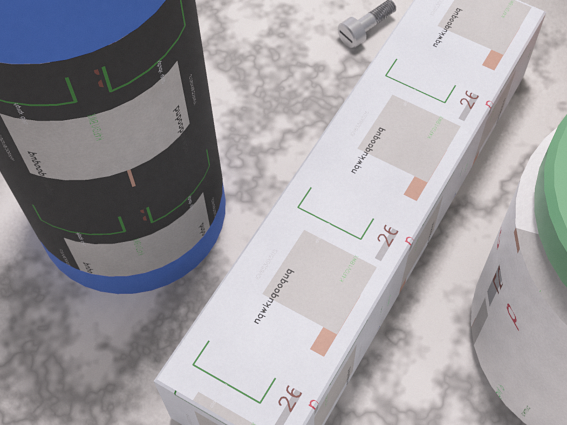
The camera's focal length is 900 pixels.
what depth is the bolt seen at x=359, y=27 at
35.6 centimeters
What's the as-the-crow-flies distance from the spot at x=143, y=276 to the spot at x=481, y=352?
11.5 centimeters
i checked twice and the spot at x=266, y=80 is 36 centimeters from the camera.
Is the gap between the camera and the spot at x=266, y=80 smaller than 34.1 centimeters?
No
